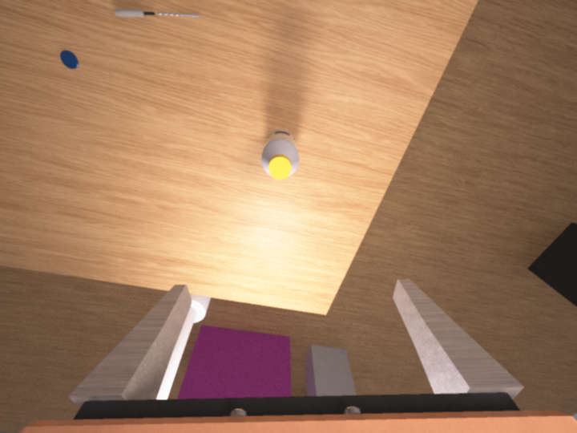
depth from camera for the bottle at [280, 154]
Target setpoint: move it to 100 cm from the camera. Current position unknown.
31.5 cm
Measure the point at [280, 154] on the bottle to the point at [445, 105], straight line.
128 cm
